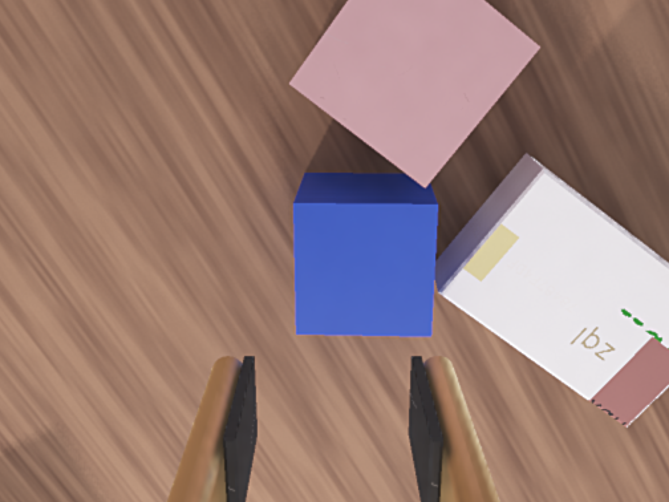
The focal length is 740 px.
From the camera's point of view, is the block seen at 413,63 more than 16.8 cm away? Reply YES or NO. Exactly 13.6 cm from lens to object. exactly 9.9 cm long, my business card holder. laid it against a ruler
NO

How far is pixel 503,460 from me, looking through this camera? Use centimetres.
The depth is 19.9 cm.

